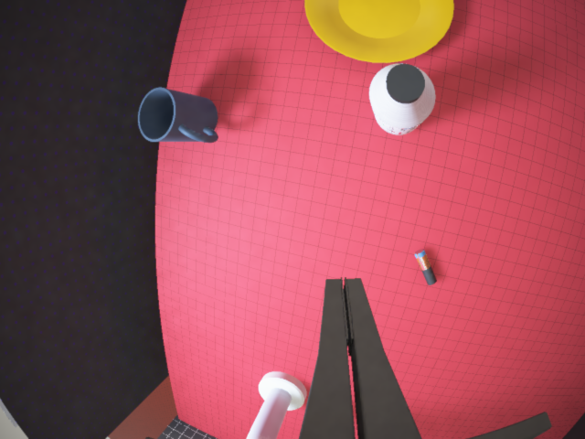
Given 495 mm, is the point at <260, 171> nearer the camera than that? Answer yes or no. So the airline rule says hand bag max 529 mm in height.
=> Yes
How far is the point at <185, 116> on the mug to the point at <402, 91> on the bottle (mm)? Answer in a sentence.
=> That's roughly 267 mm.
